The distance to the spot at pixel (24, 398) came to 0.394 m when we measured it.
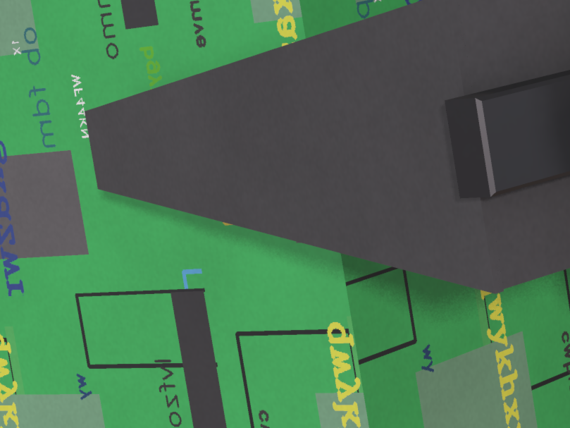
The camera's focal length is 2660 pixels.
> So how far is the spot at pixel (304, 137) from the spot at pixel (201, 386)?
about 0.072 m
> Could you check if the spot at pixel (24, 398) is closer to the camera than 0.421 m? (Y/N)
Y
